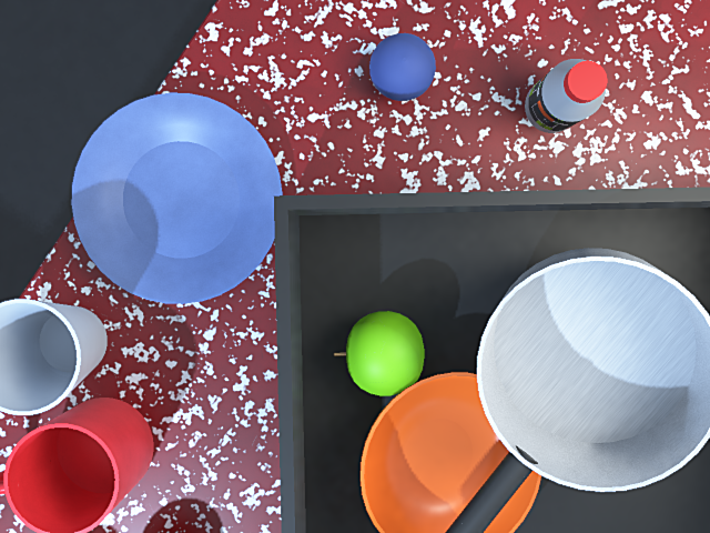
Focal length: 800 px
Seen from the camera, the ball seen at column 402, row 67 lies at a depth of 66.5 cm.
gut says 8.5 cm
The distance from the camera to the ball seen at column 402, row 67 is 66.5 cm.
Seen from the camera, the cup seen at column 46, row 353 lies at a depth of 72.4 cm.
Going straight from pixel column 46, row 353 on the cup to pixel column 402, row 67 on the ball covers 40.5 cm.
